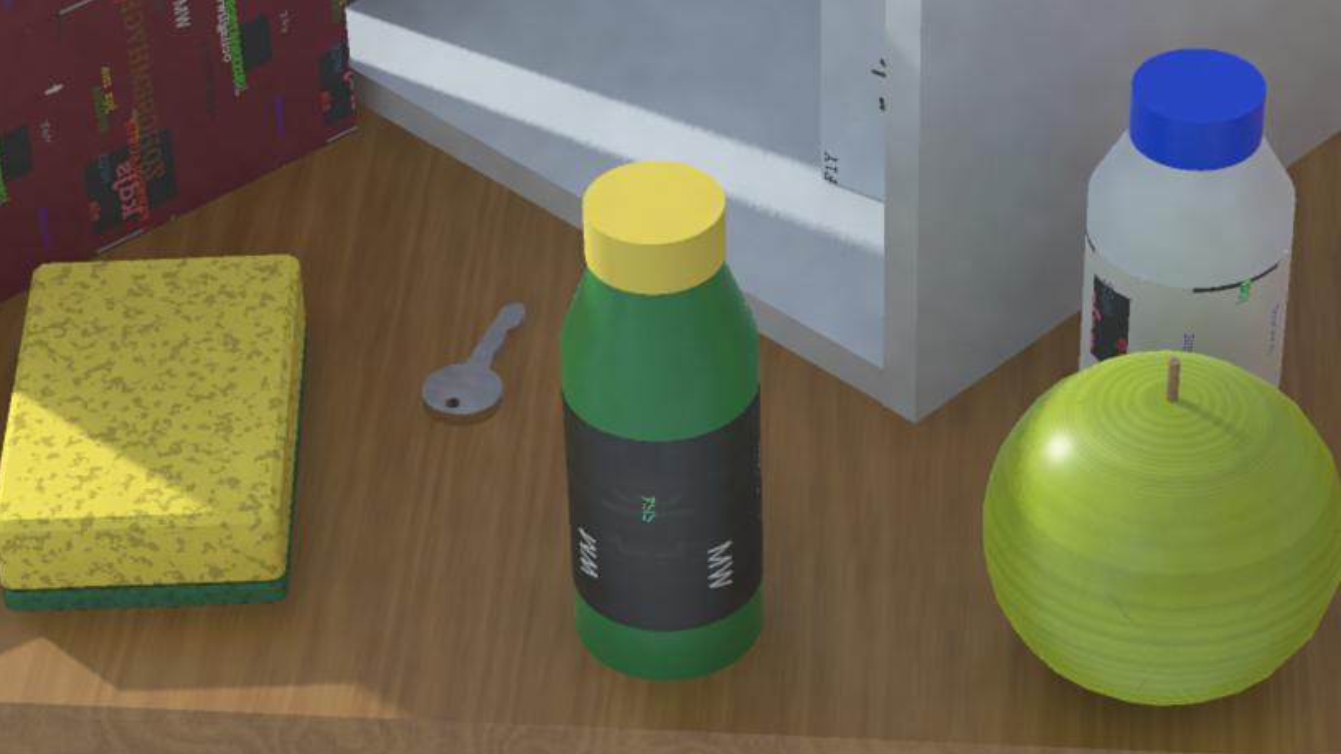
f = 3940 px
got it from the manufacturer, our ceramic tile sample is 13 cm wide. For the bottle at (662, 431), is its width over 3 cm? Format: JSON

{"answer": true}

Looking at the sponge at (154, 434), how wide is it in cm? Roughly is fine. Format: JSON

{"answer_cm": 7}

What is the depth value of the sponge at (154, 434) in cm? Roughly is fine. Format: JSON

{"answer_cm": 92}

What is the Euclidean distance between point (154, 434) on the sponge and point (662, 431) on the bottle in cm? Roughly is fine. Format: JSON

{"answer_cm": 14}

